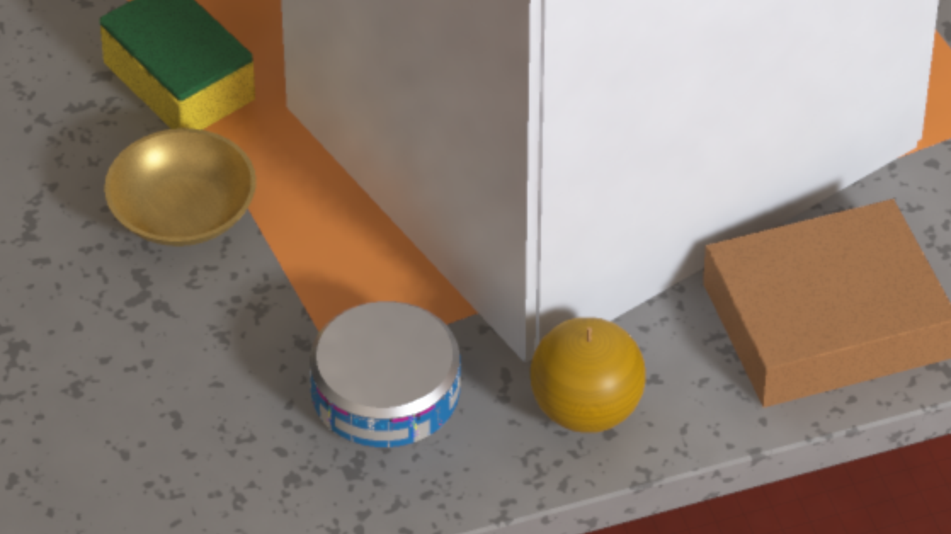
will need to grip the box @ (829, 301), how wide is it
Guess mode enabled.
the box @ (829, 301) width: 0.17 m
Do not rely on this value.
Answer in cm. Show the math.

Depth: about 209.6 cm
Edge pixels: (726, 329), (935, 274)
Apparent size = sqrt((935 - 726)^2 + (329 - 274)^2) = 216 px
Focal length: about 3640 px
True size = depth * apparent size / focal length = 209.6 * 216 / 3640 = 12.4 cm
